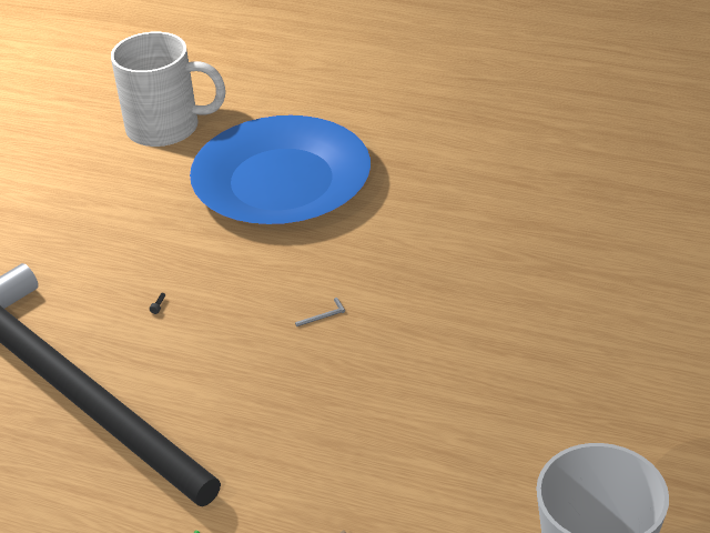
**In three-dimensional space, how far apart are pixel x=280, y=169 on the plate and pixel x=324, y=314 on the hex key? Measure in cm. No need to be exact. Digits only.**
22

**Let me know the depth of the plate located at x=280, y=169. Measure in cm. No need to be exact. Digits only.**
133

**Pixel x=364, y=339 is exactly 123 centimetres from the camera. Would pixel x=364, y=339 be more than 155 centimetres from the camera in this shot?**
No

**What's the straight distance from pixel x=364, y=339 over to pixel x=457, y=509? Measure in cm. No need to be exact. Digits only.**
22

